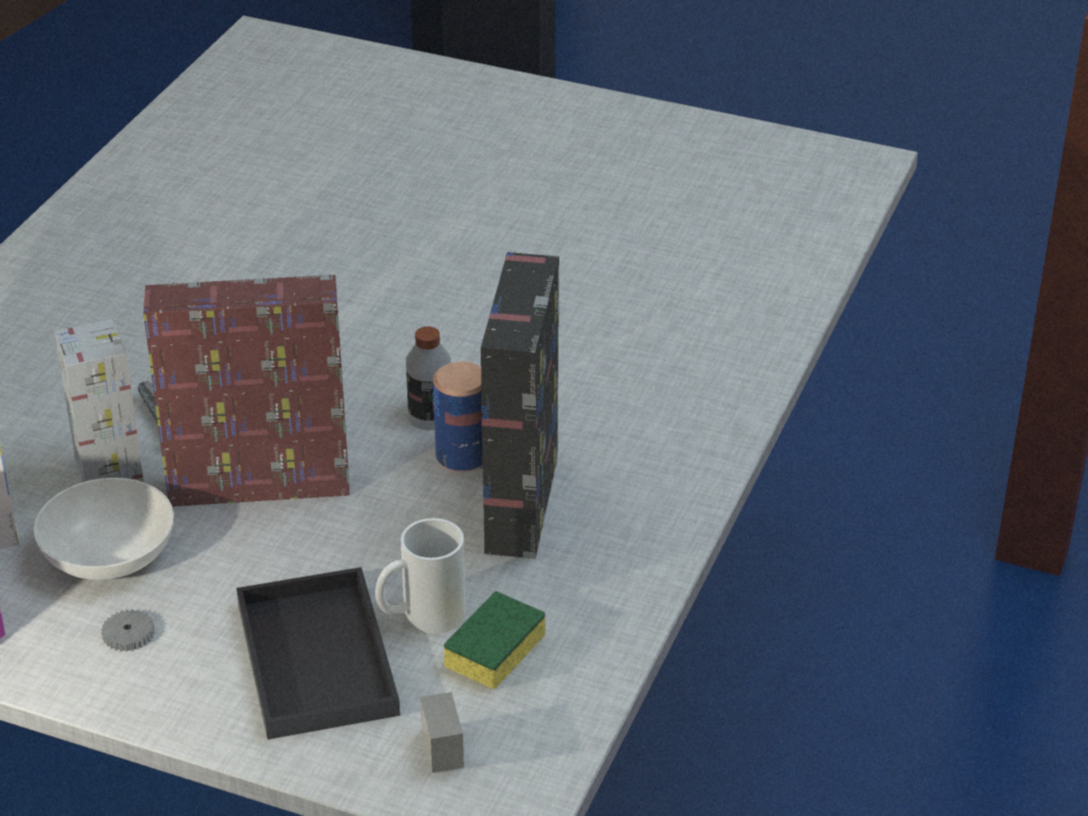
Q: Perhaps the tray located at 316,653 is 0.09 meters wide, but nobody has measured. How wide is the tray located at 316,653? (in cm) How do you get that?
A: Depth ≈ 242.8 cm
Opposite edges: (251, 666), (381, 638)
Apparent size = √((381 - 251)² + (666 - 638)²) = 133 px
Focal length ≈ 2260 px
Real size = depth · apparent size / focal length = 242.8 · 133 / 2260 = 14.3 cm
